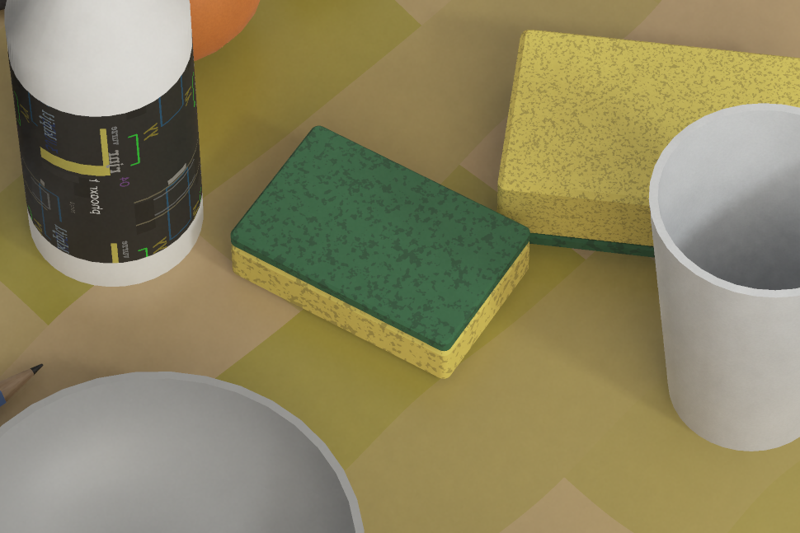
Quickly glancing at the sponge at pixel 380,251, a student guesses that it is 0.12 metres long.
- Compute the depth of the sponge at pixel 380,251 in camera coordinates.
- 1.54 metres
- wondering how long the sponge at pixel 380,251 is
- 0.1 metres
